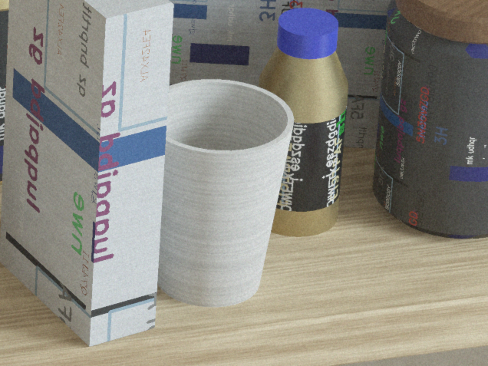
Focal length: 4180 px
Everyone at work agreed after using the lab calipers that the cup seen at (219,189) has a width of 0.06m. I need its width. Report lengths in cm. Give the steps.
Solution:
Physical span = 6.0 cm (from the question)
Answer: 6.0 cm
